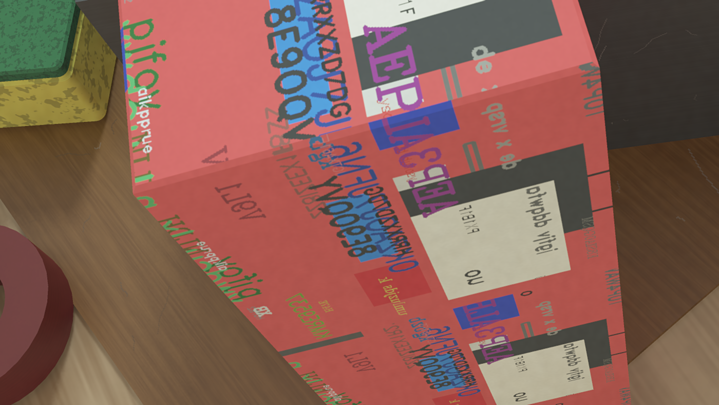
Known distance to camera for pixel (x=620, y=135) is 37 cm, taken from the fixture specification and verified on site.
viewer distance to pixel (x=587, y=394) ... 29 cm
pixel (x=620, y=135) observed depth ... 37 cm
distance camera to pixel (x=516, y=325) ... 24 cm
